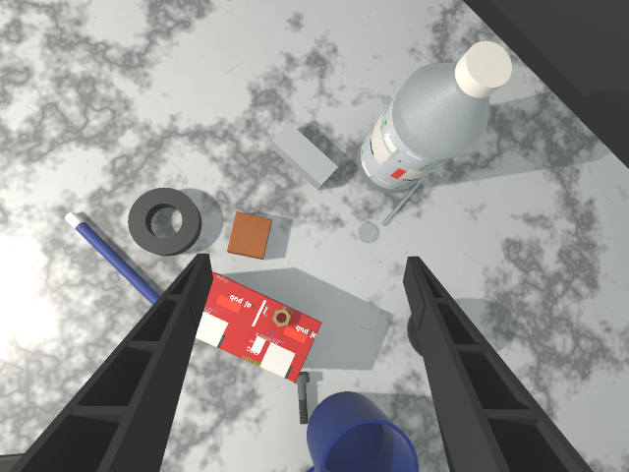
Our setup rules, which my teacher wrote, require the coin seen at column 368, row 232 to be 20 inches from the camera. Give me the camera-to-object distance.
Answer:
15.5 inches
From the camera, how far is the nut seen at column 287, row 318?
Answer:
12.1 inches
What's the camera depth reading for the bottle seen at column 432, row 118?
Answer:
10.5 inches
